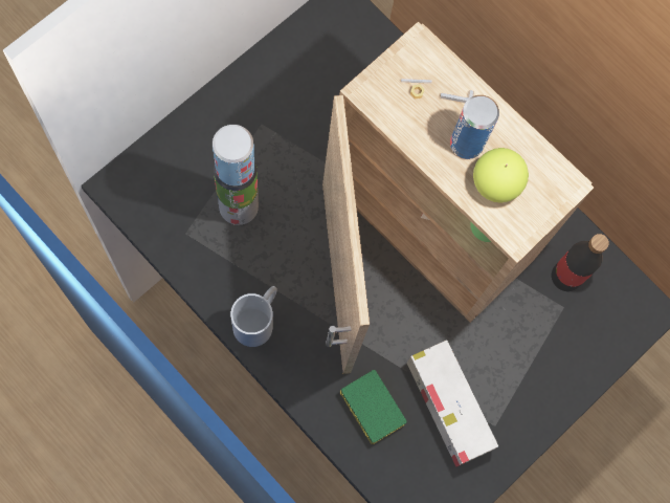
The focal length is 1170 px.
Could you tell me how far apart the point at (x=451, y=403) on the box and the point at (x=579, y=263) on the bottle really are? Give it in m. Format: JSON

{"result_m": 0.33}

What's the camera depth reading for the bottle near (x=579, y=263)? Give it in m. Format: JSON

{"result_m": 2.05}

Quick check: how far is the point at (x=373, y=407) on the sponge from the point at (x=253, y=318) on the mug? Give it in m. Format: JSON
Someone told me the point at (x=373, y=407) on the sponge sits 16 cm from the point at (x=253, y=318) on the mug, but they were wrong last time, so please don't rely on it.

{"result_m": 0.27}

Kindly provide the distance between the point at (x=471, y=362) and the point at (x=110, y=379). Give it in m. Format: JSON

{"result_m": 1.24}

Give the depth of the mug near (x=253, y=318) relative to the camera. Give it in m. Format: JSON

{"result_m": 2.15}

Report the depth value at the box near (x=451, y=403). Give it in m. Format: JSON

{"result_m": 2.06}

